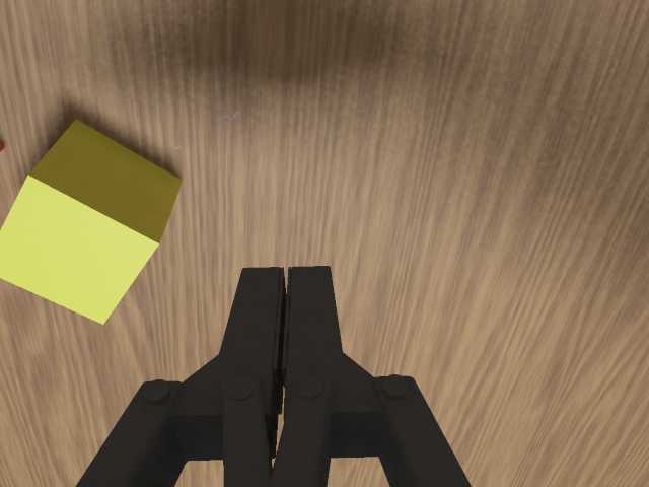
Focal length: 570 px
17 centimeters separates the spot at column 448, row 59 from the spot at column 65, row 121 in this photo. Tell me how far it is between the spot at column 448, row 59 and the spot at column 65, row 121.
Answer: 17 centimeters
